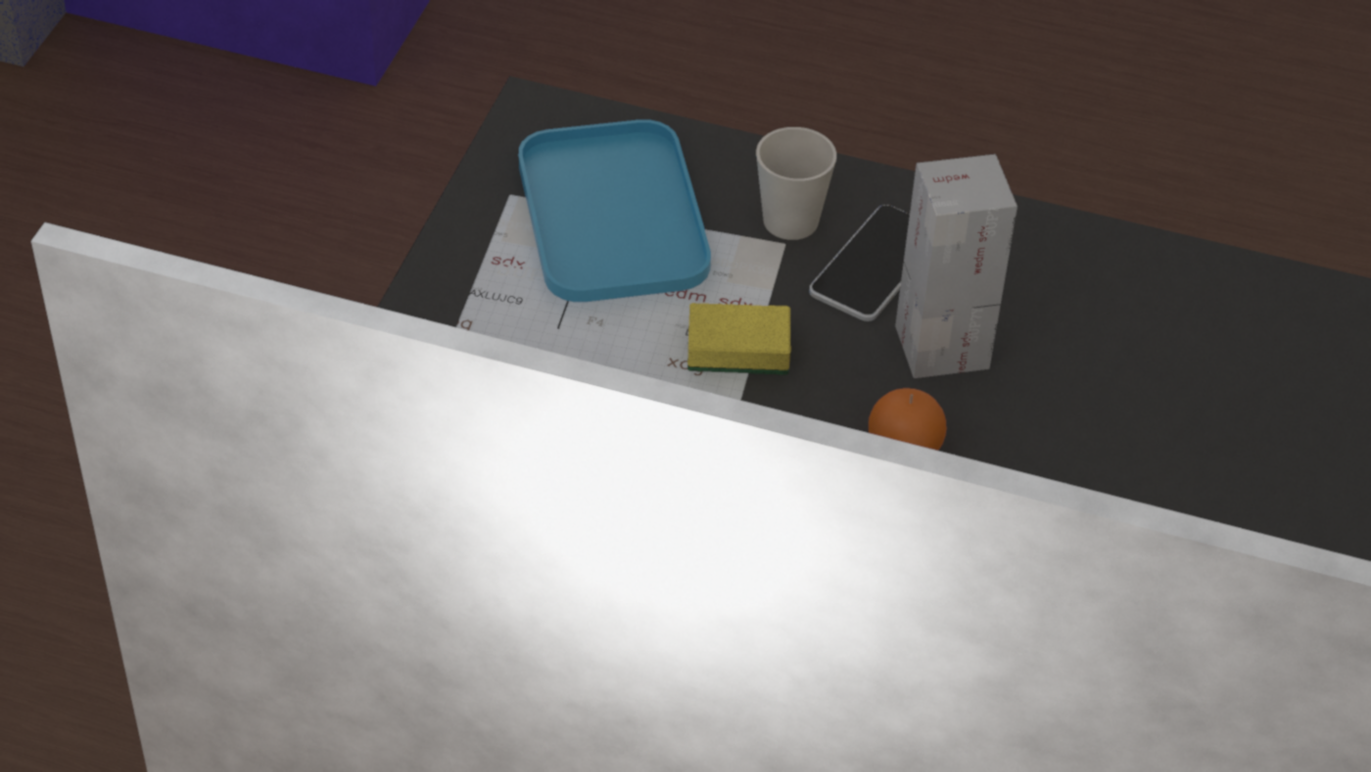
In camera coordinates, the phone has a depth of 2.57 m.
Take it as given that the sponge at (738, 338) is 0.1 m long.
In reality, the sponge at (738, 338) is 0.07 m wide.
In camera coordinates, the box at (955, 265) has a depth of 2.43 m.
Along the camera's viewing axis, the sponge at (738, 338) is 2.52 m out.
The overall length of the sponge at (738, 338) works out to 0.1 m.
